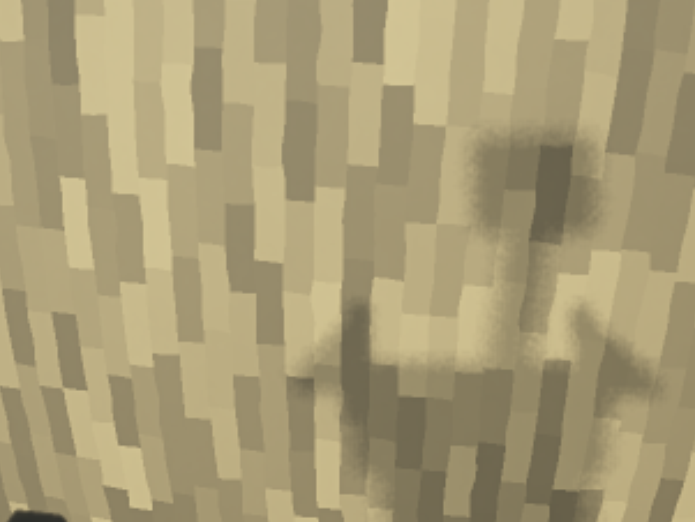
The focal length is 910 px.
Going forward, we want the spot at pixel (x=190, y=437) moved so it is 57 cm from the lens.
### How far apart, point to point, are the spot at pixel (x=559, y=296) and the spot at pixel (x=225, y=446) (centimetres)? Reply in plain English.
Between the spot at pixel (x=559, y=296) and the spot at pixel (x=225, y=446), the distance is 17 cm.

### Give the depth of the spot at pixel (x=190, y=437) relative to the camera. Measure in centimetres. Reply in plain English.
The spot at pixel (x=190, y=437) has a depth from the camera of 41.6 cm.

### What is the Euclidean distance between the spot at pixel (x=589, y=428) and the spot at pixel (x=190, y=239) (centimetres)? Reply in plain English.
From the spot at pixel (x=589, y=428) to the spot at pixel (x=190, y=239) it is 18.9 cm.

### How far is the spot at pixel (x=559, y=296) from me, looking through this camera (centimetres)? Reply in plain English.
The camera sees the spot at pixel (x=559, y=296) at a depth of 35.6 cm.

